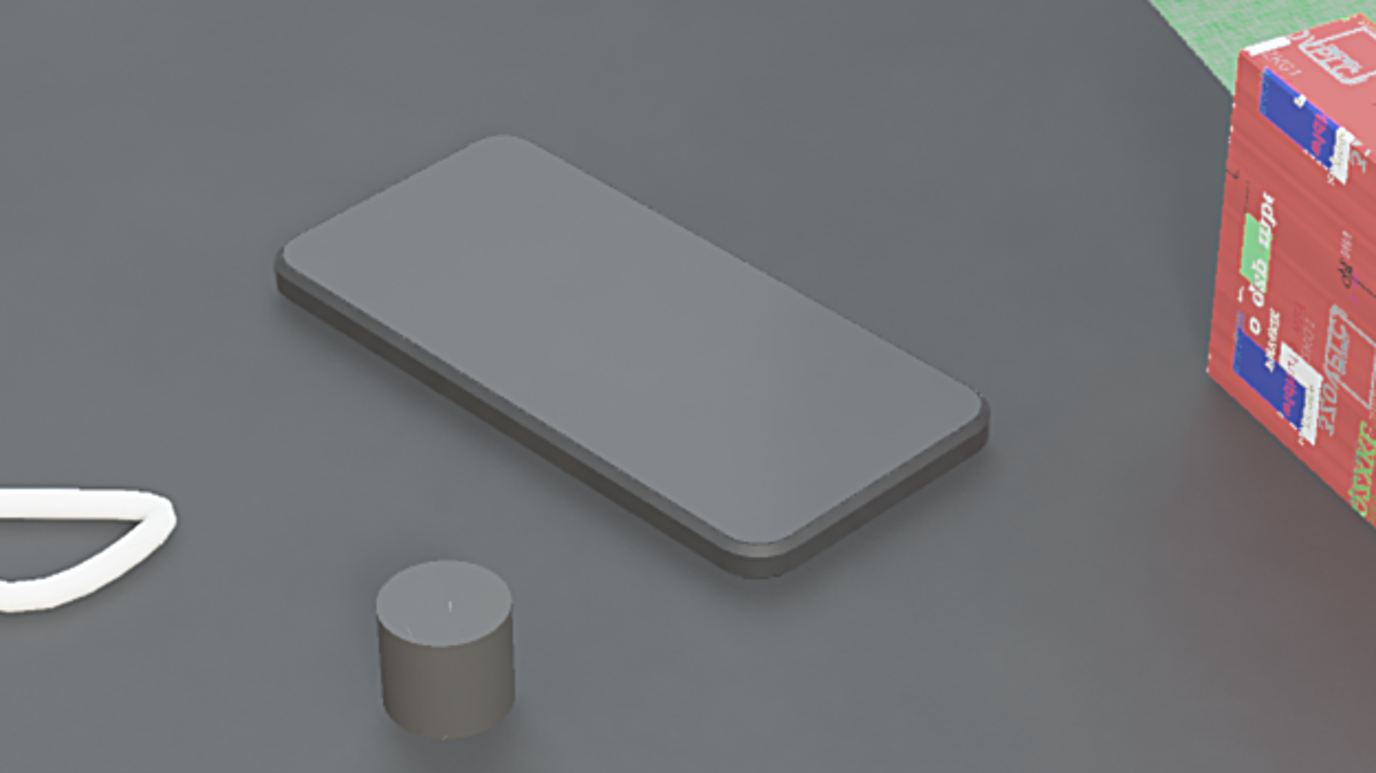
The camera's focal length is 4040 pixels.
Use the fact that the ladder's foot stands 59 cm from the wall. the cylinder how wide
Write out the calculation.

Distance ≈ 71.2 cm
Endpoints: (380, 653), (512, 647)
Size in the image = √((512 - 380)² + (653 - 647)²) = 132 px
True size = distance × size in the image / focal length = 71.2 × 132 / 4040 = 2.3 cm
